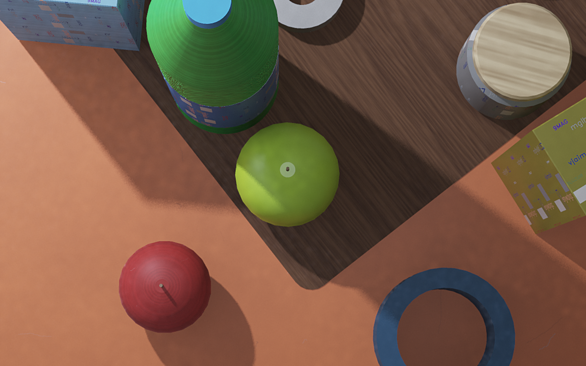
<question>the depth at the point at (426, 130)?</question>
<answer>126.1cm</answer>
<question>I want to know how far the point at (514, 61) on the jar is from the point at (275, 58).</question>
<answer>19.6cm</answer>
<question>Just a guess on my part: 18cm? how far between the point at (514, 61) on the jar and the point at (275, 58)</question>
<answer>19.6cm</answer>
